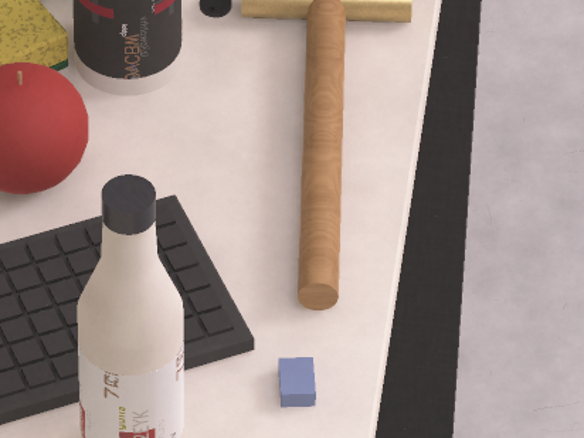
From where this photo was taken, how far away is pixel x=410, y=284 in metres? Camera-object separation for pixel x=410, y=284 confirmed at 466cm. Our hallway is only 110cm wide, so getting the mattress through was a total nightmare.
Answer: 4.66
